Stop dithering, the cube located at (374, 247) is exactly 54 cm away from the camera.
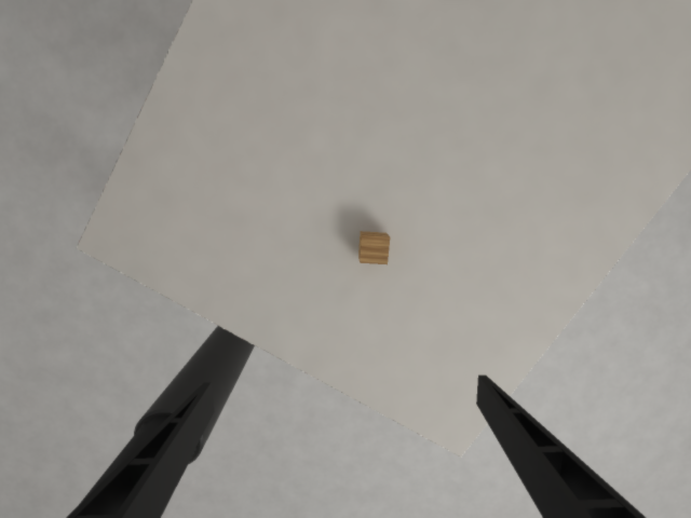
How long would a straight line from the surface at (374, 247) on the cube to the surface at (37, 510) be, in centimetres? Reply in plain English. 264.1 cm
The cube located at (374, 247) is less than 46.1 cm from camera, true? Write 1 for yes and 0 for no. 0
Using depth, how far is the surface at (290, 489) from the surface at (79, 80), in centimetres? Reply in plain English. 221.8 cm
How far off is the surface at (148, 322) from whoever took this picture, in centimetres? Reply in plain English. The camera is 171.9 cm from the surface at (148, 322).
